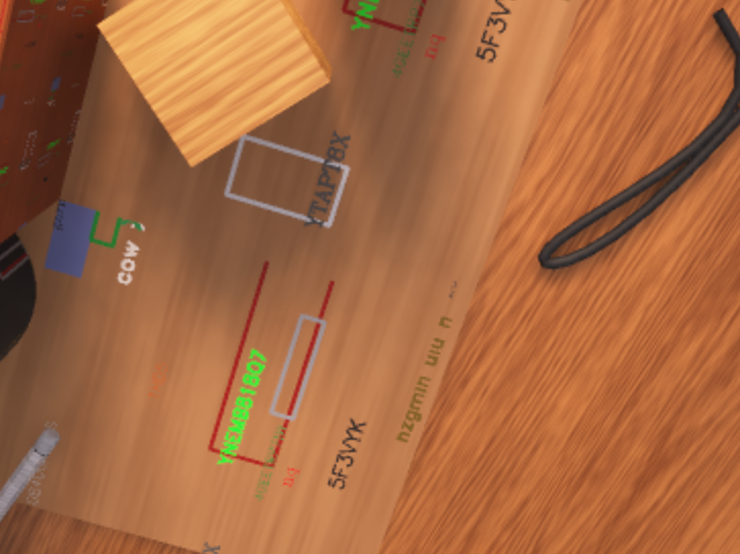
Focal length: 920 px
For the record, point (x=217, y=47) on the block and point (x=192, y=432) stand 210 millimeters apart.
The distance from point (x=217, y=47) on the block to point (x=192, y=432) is 210 millimeters.
